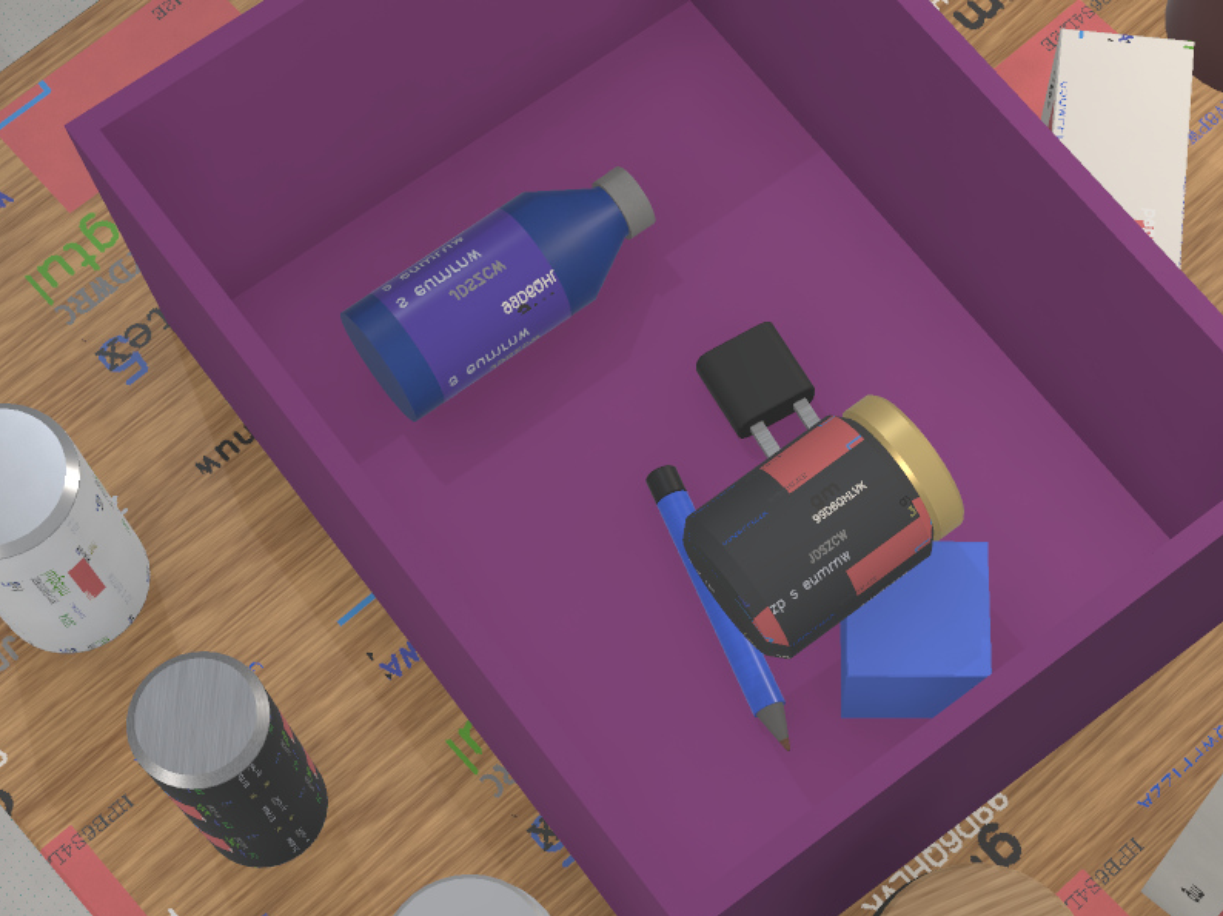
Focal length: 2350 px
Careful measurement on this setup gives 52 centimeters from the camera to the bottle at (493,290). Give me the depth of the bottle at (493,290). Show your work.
Depth ≈ 52.0 cm (given)
No estimate is needed, so the answer is 52.0 cm.
